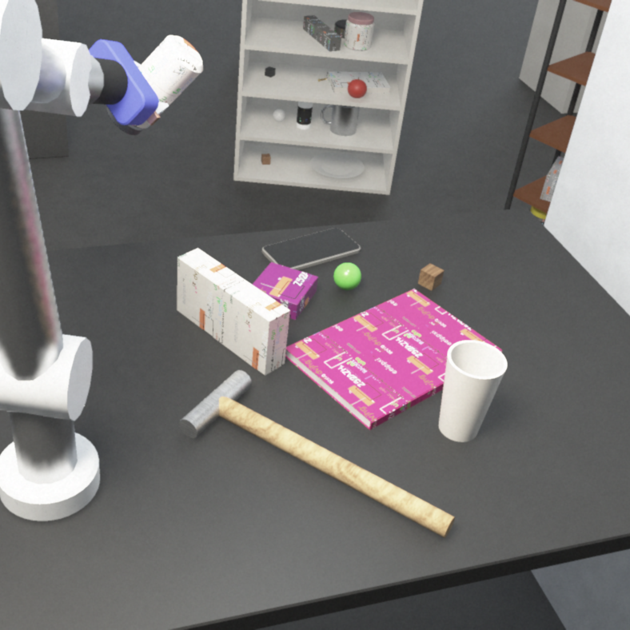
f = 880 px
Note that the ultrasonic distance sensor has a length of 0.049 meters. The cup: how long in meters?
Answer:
0.12 meters
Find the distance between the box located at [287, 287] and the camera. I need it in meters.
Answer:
1.235 meters
